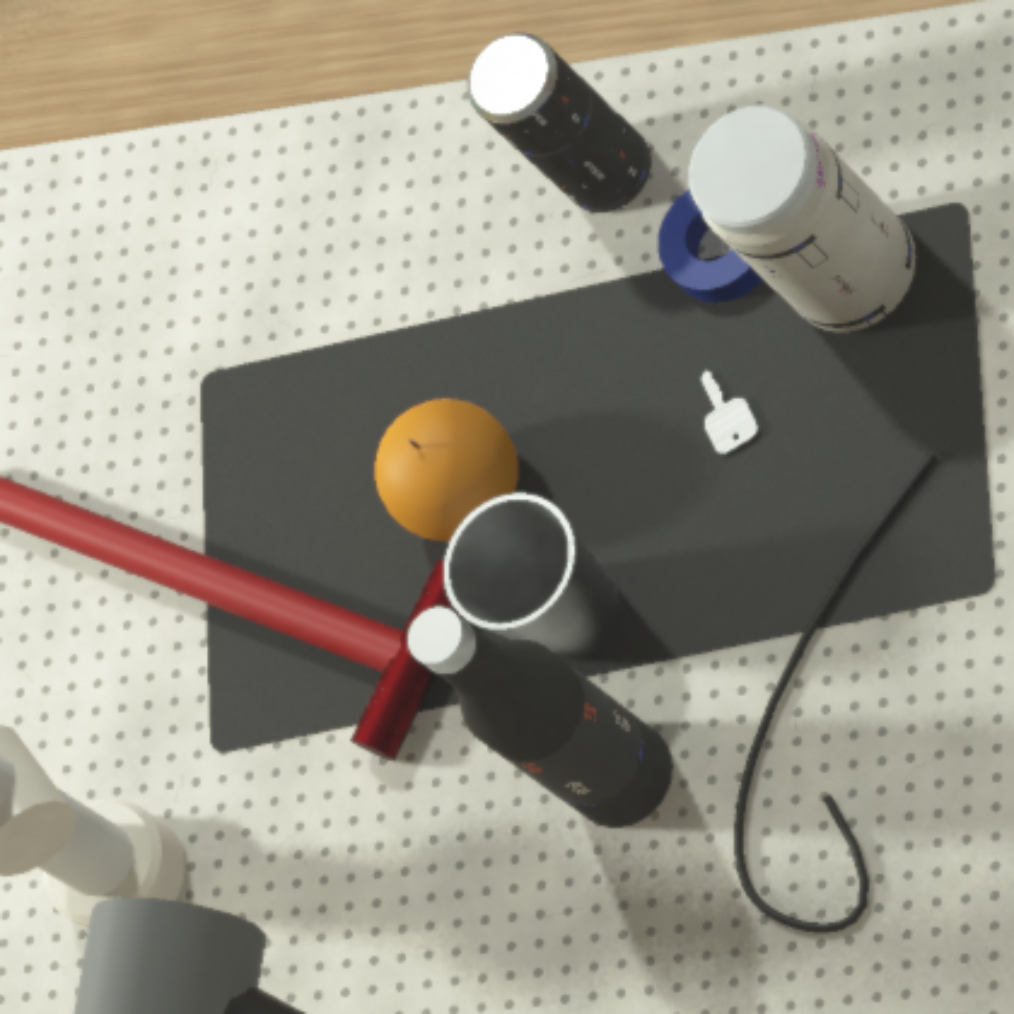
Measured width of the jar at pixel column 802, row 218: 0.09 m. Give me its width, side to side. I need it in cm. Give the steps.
Actual size ≈ 9.0 cm, as given
No estimate is needed, so the answer is 9.0 cm.
